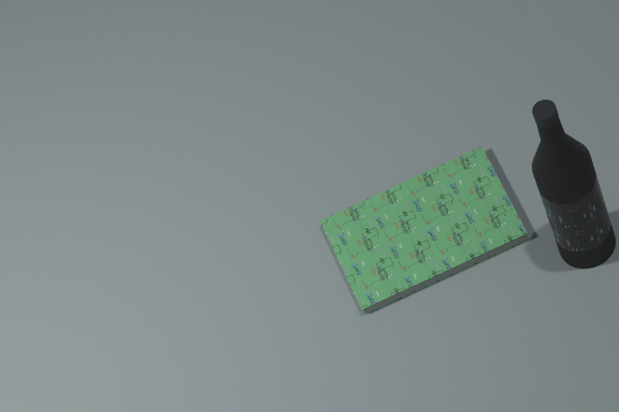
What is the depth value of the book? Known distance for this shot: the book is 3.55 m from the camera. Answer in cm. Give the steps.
Depth = 355.0 cm (given)
There's nothing to calculate: the depth is 355.0 cm.
